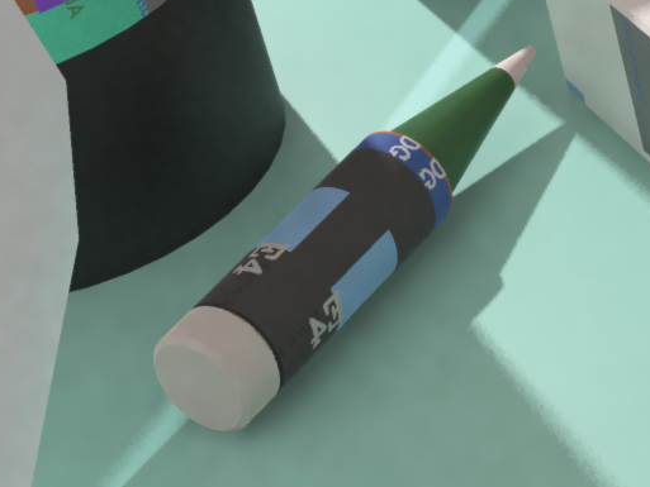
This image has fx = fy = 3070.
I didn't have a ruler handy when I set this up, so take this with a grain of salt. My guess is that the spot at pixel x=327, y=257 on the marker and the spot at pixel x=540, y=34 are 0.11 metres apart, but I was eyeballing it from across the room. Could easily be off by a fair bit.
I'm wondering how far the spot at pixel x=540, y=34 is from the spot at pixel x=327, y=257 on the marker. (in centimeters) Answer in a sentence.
The segment joining the spot at pixel x=327, y=257 on the marker and the spot at pixel x=540, y=34 has a length of 8.4cm.
